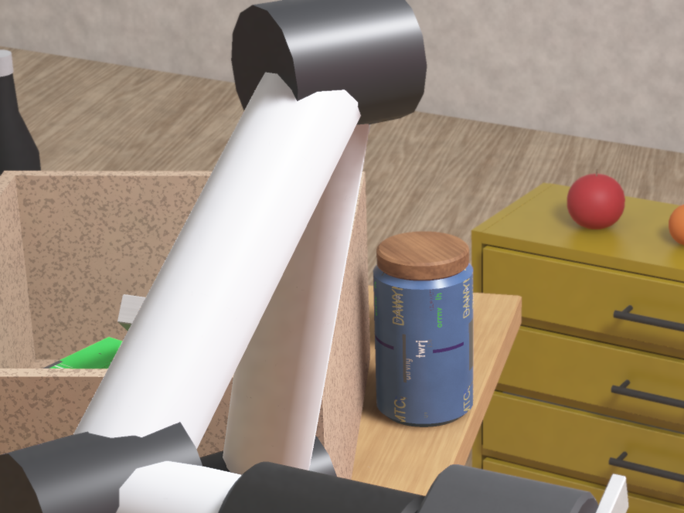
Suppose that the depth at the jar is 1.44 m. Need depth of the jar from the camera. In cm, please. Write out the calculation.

Distance from the camera = 144.0 cm, as given
There's nothing to calculate: the depth is 144.0 cm.
